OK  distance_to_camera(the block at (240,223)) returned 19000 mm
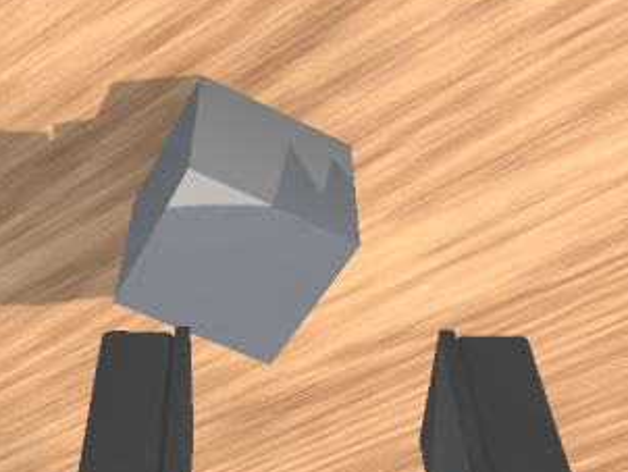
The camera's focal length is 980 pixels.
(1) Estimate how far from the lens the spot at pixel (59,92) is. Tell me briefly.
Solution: The camera is 174 mm from the spot at pixel (59,92).
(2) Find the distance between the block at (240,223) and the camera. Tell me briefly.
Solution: That 19000 mm doesn't fit this picture. I'd estimate 154 mm.
